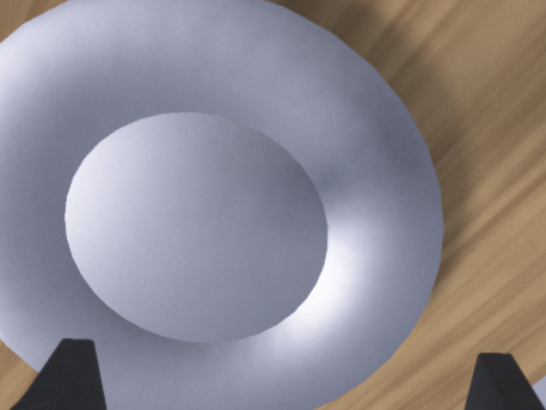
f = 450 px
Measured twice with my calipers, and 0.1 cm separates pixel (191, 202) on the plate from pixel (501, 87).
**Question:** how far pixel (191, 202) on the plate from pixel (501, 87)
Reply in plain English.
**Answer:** I think there's been a mix-up: it looks like 0.102 m, not 0.1 cm.

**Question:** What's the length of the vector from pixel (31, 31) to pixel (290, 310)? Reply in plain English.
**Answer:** They're about 0.119 m apart.

